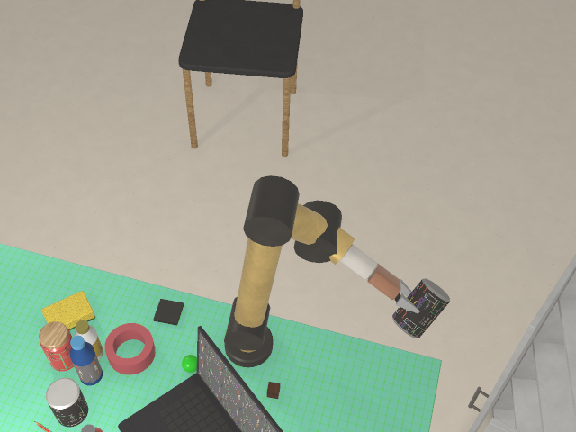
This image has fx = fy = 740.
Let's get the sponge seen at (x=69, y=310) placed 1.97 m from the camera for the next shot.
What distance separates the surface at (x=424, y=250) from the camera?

Roughly 2.82 m.

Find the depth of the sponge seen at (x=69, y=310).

Roughly 1.85 m.

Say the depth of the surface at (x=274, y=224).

Roughly 1.35 m.

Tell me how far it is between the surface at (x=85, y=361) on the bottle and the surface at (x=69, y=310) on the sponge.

Roughly 0.21 m.

